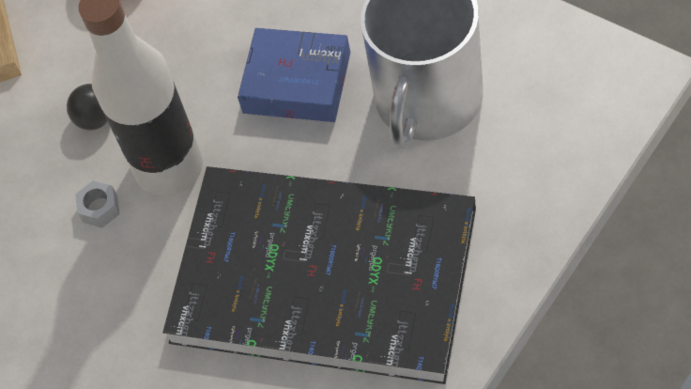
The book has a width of 152 millimetres.
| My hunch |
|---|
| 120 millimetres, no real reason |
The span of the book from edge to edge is 152 millimetres.
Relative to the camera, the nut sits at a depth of 1272 millimetres.
